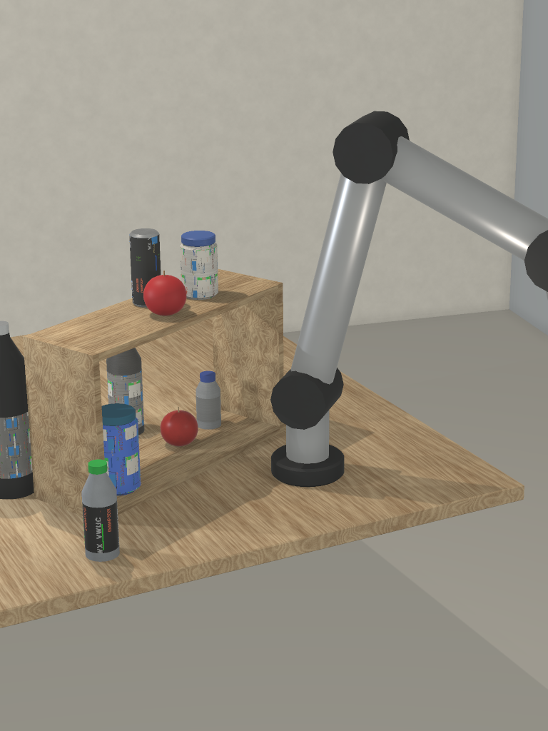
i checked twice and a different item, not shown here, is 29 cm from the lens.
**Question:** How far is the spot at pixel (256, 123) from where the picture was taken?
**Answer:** Approximately 587 cm

